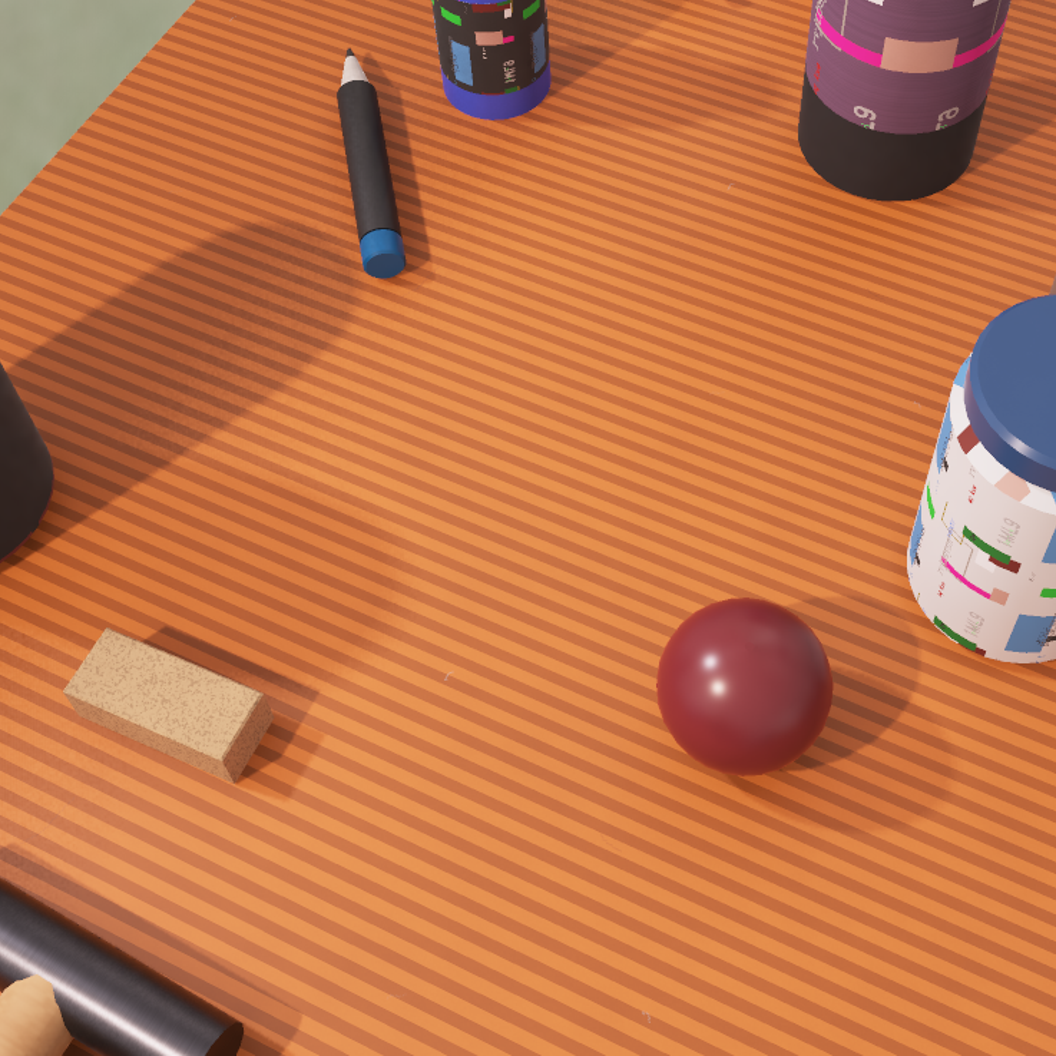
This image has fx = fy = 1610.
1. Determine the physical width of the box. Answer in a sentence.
For the box, the width is 1.1 in.
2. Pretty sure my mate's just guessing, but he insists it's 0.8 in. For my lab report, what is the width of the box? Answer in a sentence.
Edge to edge, the box spans 1.1 in.
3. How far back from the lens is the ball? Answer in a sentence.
The depth of the ball is 19.4 in.
